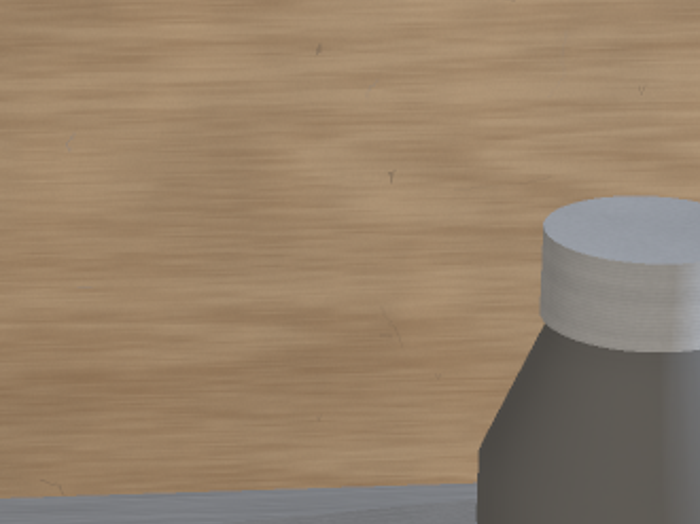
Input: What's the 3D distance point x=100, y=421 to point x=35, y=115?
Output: 10.3cm
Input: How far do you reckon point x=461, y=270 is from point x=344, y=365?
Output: 4.8cm
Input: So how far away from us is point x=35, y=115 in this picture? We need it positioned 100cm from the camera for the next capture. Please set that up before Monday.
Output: 97.4cm
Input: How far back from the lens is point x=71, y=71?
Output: 97.1cm
